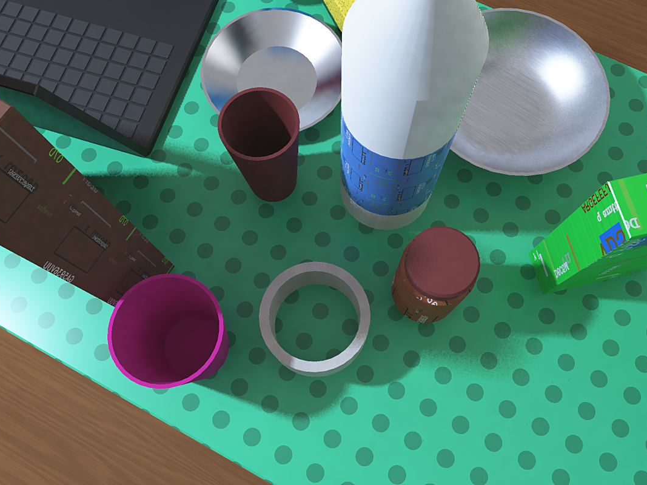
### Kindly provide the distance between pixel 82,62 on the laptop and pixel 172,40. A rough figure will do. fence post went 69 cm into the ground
9 cm

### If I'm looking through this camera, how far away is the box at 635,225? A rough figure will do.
38 cm

